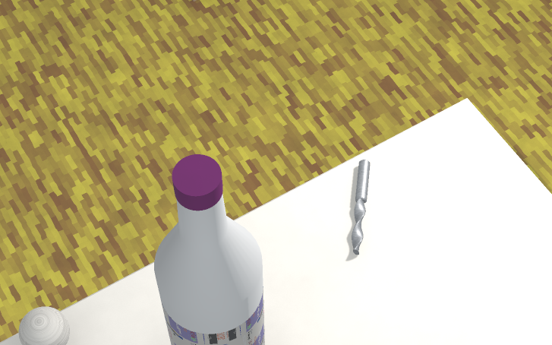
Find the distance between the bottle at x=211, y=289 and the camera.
approx. 26.4 inches
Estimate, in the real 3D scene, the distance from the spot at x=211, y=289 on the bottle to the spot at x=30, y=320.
approx. 9.3 inches
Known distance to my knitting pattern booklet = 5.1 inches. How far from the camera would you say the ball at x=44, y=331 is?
approx. 32.8 inches
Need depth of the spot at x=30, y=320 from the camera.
approx. 32.9 inches
